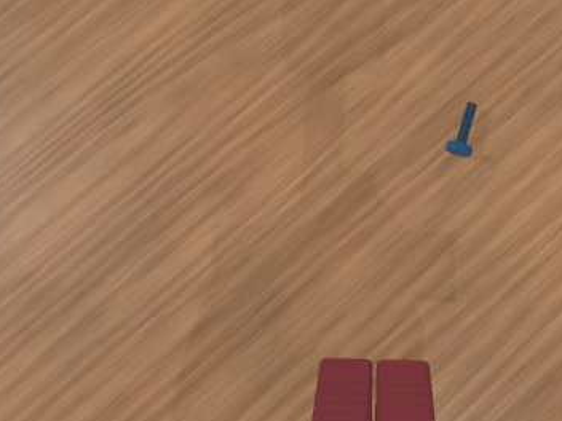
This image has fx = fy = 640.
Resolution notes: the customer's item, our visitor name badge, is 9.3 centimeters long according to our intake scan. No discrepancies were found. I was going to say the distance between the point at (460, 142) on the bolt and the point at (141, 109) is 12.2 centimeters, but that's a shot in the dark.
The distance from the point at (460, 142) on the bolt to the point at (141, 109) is 15.7 centimeters.
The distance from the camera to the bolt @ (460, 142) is 27.5 centimeters.
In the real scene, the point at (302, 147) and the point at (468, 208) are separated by 8.3 centimeters, point to point.
